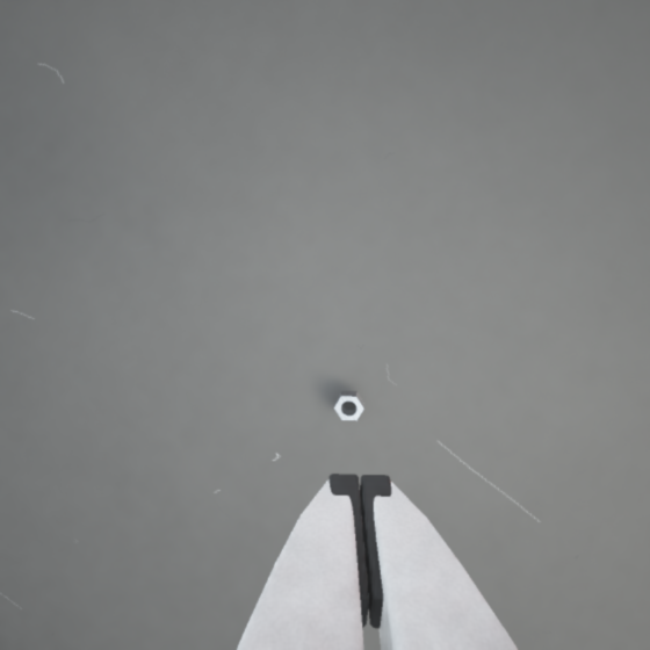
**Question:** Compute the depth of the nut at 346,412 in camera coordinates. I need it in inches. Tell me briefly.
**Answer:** The nut at 346,412 sits 8 inches from the camera.

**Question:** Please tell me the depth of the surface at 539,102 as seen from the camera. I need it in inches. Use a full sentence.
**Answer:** The camera sees the surface at 539,102 at a depth of 6 inches.

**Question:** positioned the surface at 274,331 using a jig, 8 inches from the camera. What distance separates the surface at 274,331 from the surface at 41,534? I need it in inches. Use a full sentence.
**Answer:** In the real scene, the surface at 274,331 and the surface at 41,534 are separated by 9 inches, point to point.

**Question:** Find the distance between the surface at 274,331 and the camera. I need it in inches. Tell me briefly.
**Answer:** The depth of the surface at 274,331 is 8 inches.

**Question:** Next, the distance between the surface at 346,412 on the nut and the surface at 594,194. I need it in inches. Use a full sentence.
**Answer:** The 3D distance between the surface at 346,412 on the nut and the surface at 594,194 comes to 6 inches.

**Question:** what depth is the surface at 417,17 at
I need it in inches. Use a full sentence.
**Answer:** The surface at 417,17 has a depth from the camera of 6 inches.

